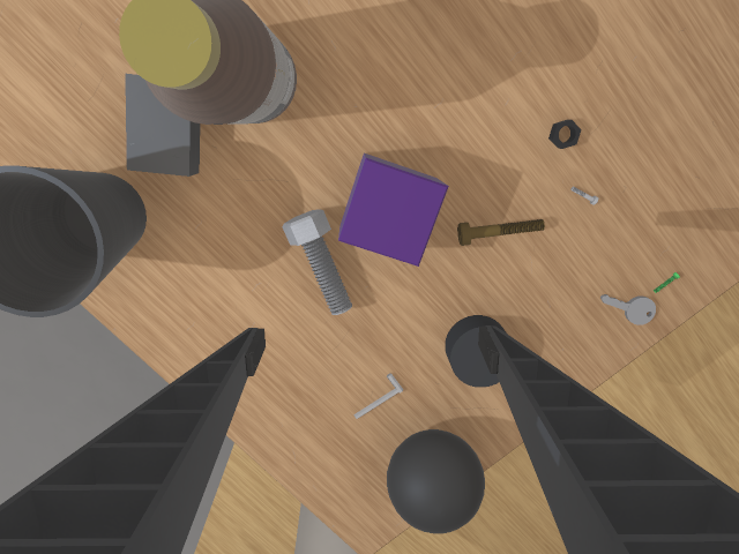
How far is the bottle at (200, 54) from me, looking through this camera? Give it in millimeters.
Close to 180 millimeters.
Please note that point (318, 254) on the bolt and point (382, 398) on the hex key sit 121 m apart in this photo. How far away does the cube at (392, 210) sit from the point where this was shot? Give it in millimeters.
About 310 millimeters from the camera.
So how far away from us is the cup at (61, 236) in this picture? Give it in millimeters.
344 millimeters from the camera.
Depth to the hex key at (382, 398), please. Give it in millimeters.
About 395 millimeters.
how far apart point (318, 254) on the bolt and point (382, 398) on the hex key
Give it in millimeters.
Roughly 121 millimeters. The 121 m figure must have the wrong number or unit.
